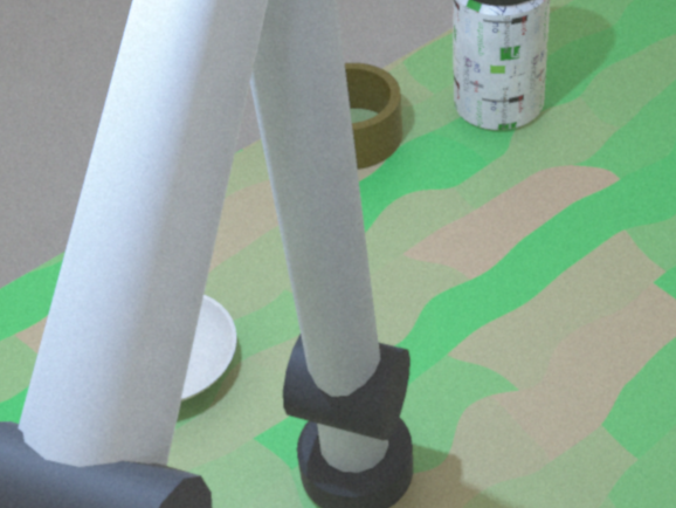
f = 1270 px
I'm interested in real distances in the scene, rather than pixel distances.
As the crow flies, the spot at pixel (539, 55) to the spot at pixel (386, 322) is 28.3 cm.
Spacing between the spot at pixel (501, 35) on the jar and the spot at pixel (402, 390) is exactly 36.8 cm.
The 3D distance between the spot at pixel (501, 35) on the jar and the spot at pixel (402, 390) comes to 36.8 cm.
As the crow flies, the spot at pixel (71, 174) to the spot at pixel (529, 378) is 166.1 cm.
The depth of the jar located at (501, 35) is 107.5 cm.
